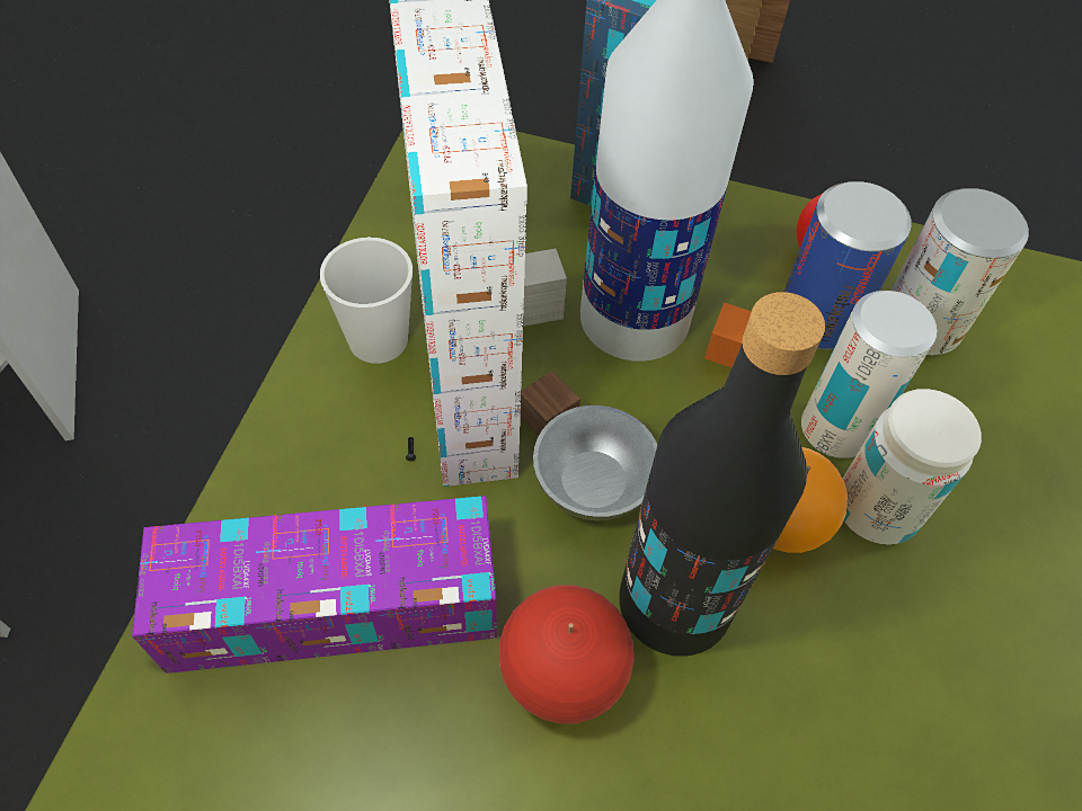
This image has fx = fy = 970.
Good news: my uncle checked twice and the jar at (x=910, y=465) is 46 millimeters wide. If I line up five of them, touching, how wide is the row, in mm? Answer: 230mm
